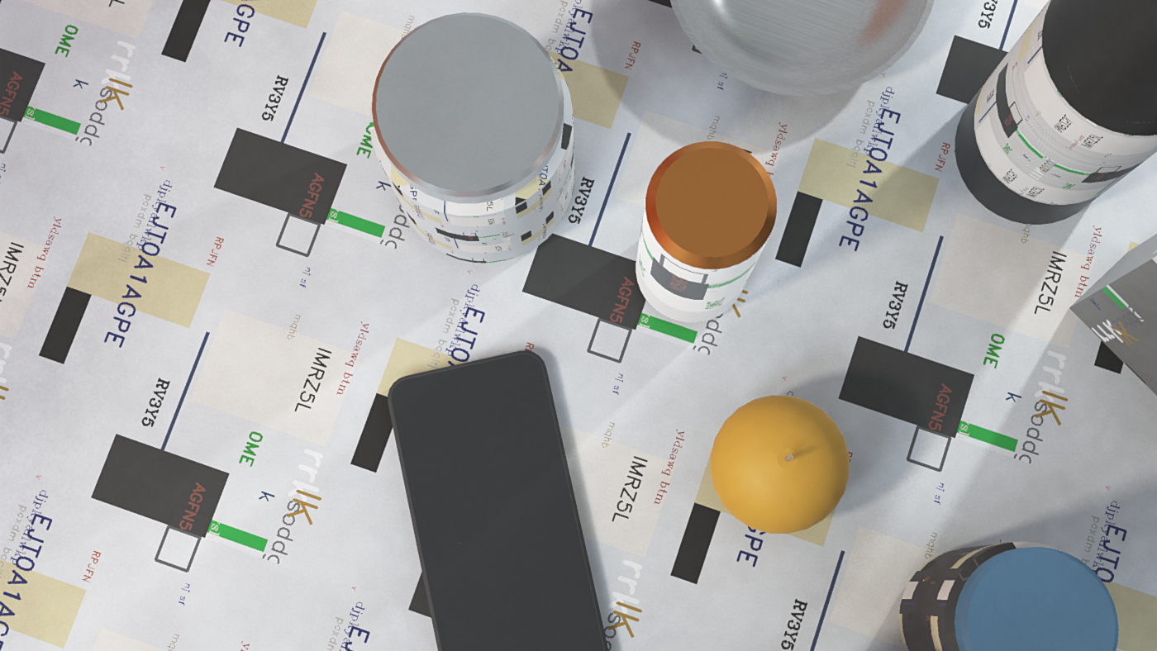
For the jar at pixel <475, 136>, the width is 3.3 inches.
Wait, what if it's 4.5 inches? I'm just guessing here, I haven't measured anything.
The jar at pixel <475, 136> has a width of 3.3 inches.
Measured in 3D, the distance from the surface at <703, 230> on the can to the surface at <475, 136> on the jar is 4 inches.
